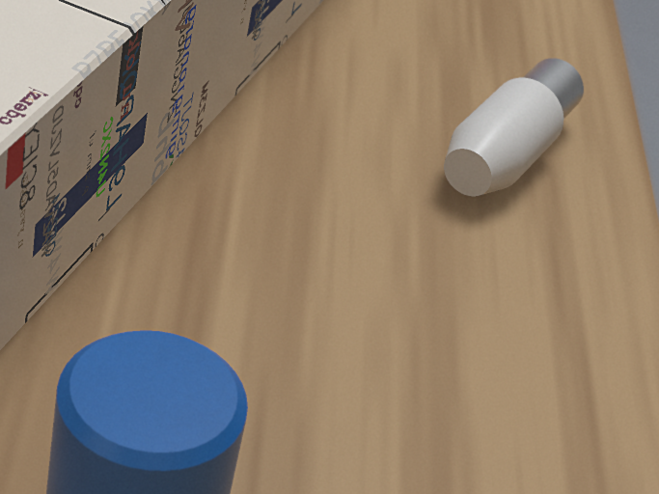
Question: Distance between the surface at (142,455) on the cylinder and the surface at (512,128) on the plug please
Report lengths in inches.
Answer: 4.3in

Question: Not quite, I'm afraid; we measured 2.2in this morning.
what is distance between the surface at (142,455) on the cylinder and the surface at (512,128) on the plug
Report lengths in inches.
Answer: 2.2in

